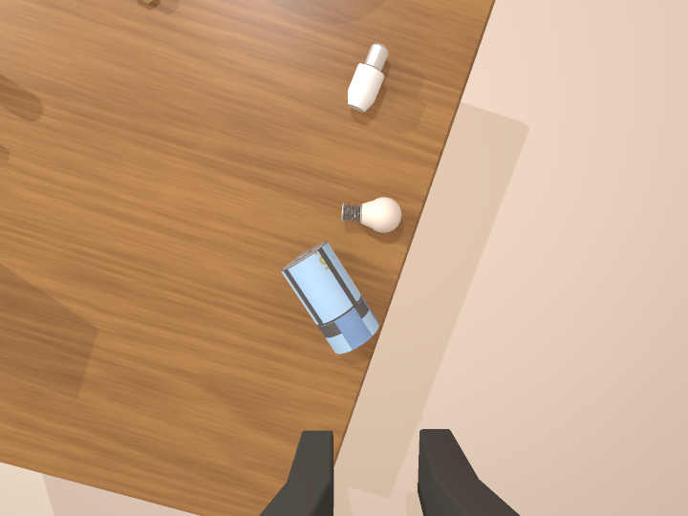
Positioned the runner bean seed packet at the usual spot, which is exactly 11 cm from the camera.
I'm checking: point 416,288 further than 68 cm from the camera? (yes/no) Yes
